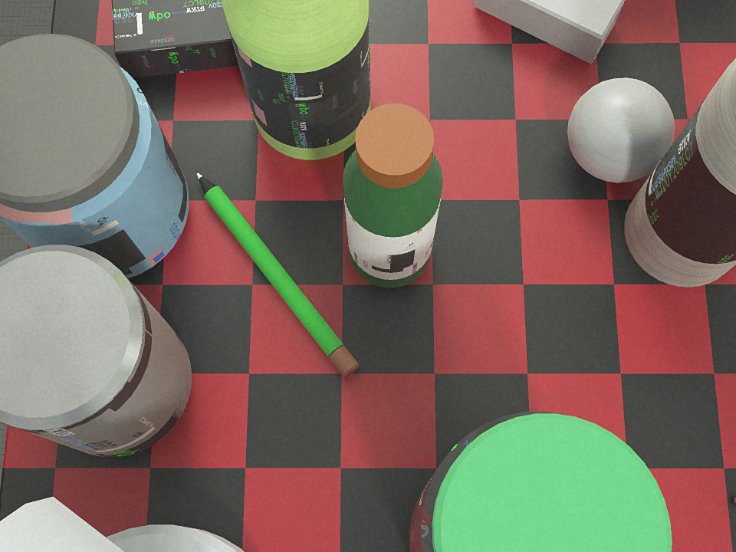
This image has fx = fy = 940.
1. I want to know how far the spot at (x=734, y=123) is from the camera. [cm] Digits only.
34.8
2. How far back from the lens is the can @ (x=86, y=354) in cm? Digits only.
36.1
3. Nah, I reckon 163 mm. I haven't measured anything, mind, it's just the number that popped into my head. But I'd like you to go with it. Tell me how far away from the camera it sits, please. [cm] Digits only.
36.1
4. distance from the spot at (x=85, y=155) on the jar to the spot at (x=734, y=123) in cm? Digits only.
25.3
